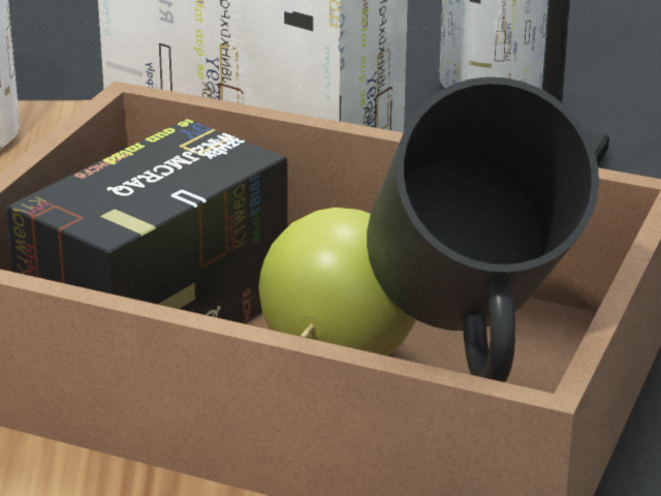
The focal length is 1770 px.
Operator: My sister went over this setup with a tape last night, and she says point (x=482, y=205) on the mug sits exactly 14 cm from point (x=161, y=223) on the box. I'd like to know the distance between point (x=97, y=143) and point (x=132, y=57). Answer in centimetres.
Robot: 14.7 cm
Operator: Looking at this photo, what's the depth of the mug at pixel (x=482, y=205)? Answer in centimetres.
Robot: 77.1 cm
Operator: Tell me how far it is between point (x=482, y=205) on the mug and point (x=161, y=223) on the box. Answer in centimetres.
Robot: 14 cm
